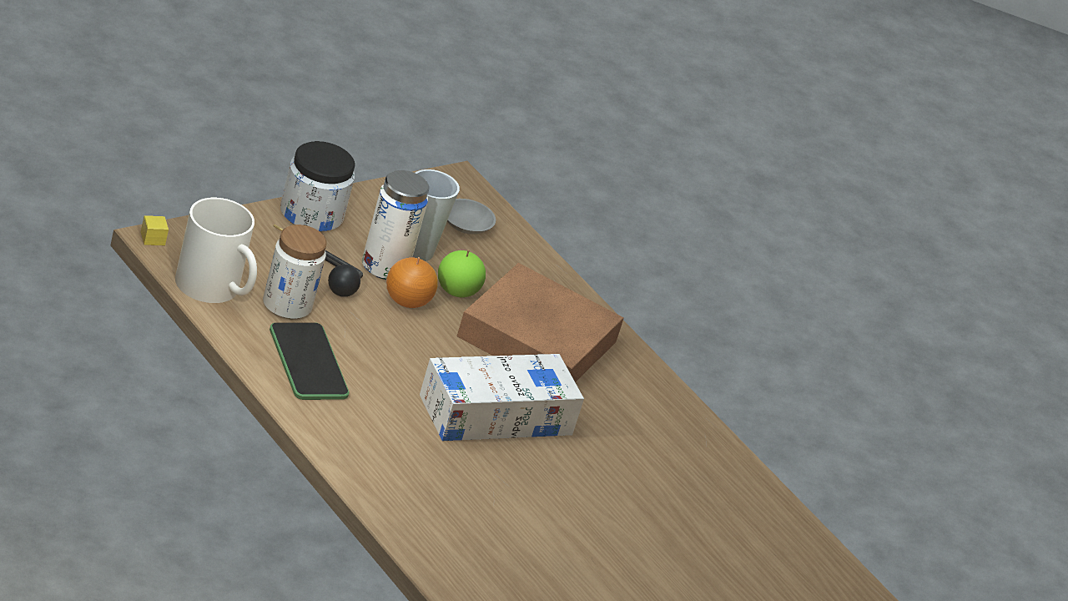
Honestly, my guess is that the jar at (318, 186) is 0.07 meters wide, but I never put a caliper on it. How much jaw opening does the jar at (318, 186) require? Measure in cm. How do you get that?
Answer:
Distance: about 418.5 cm
Edges: (286, 177), (349, 193)
Apparent size = sqrt((349 - 286)^2 + (193 - 177)^2) = 65 px
Focal length: about 3130 px
Physical size = distance * apparent size / focal length = 418.5 * 65 / 3130 = 8.7 cm
